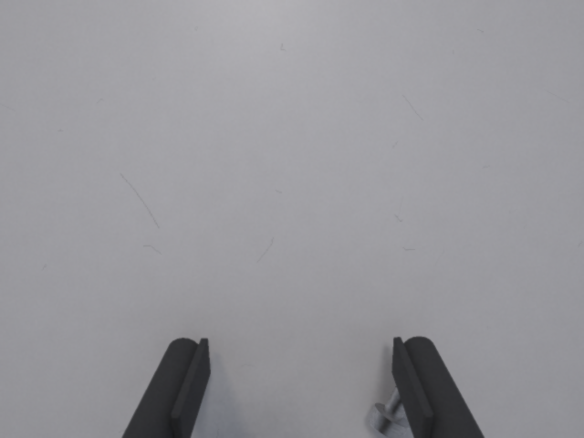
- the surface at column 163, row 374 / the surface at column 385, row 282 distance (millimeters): 68
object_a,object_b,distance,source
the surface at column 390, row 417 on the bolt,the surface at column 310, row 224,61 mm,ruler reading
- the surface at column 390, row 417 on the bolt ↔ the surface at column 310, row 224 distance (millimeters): 61
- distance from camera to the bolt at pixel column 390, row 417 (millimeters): 128
